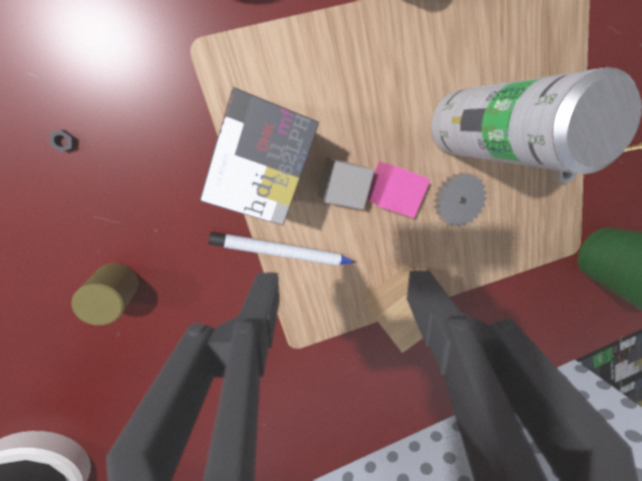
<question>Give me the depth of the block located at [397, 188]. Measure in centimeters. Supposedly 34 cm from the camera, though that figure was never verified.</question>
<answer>In camera coordinates, the block located at [397, 188] has a depth of 27.6 cm.</answer>
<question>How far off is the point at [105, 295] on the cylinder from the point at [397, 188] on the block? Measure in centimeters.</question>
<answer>Measured point to point, the point at [397, 188] on the block and the point at [105, 295] on the cylinder are 22.9 cm apart.</answer>
